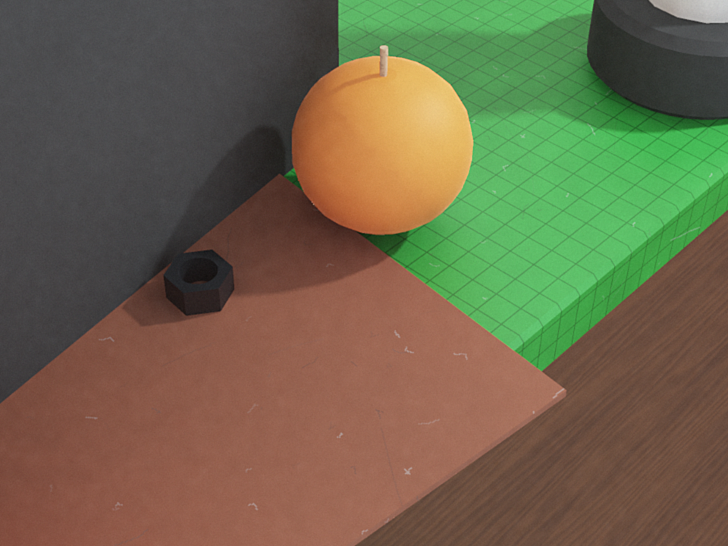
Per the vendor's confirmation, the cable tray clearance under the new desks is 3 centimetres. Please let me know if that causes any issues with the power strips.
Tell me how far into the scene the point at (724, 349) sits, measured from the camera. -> 155.2 centimetres
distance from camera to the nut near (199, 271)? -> 40.5 centimetres
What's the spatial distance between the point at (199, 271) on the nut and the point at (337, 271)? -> 4.6 centimetres
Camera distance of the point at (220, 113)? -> 40.5 centimetres
